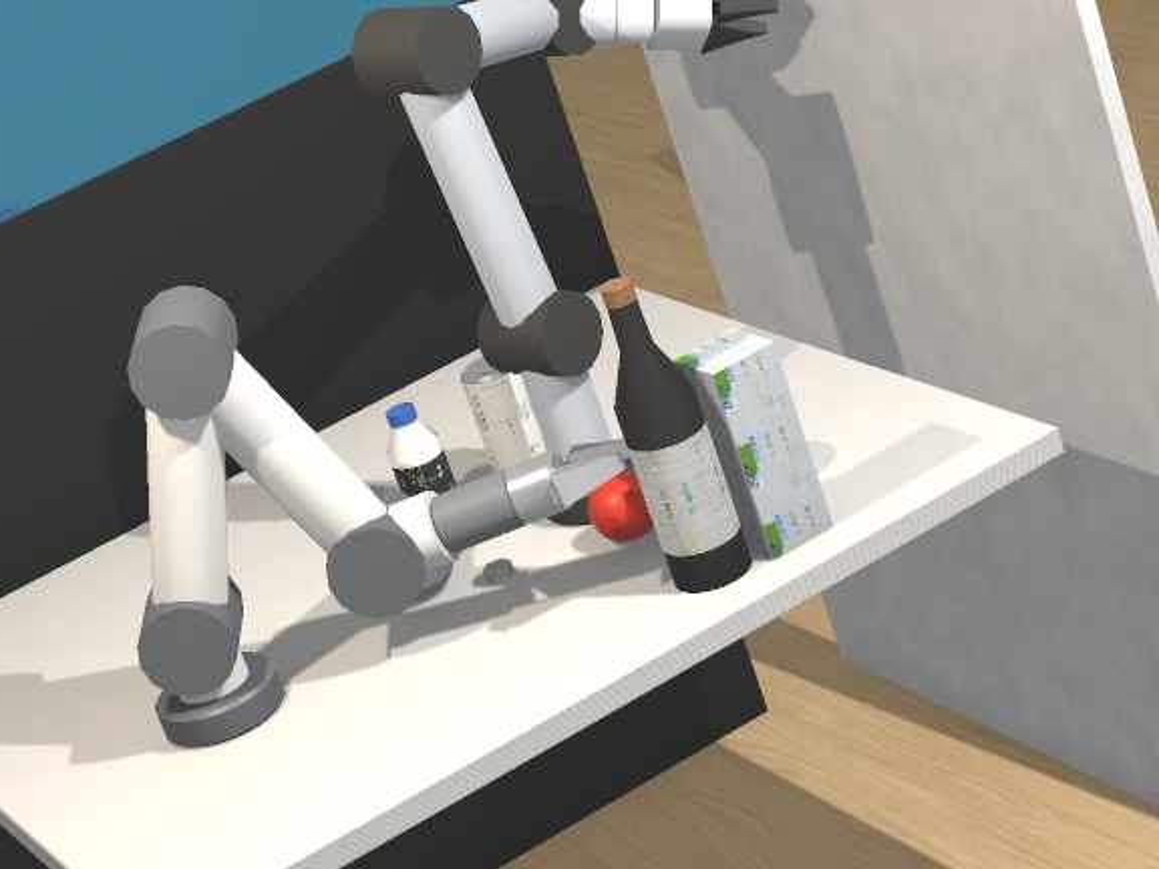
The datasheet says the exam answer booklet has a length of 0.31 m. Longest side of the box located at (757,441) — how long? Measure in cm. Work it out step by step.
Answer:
Distance ≈ 317.0 cm
Edge pixels: (717, 336), (801, 543)
Span in pixels = sqrt((801 - 717)^2 + (543 - 336)^2) = 223 px
Focal length ≈ 3430 px
Actual span = distance * span in pixels / focal length = 317.0 * 223 / 3430 = 20.6 cm
